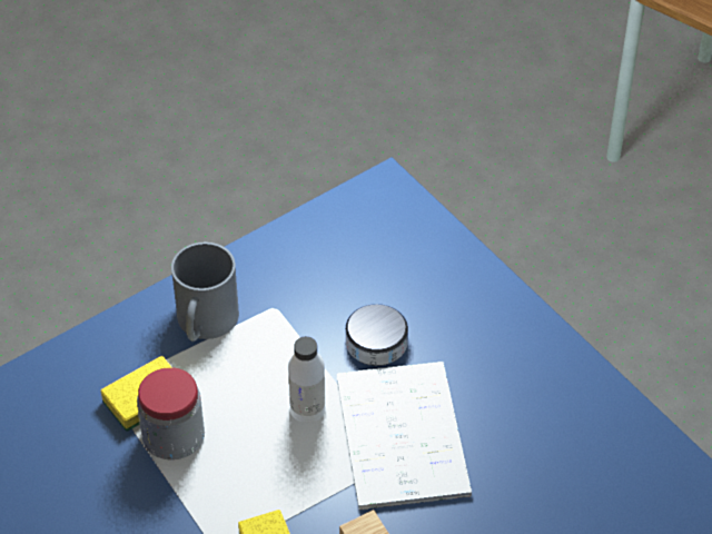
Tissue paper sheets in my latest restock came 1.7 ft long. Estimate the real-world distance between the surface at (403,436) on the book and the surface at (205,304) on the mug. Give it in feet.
Approximately 1 ft
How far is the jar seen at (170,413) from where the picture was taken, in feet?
Approximately 7.1 ft
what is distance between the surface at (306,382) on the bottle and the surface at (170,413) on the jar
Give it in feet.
Approximately 0.6 ft
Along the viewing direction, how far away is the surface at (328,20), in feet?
Approximately 12.8 ft
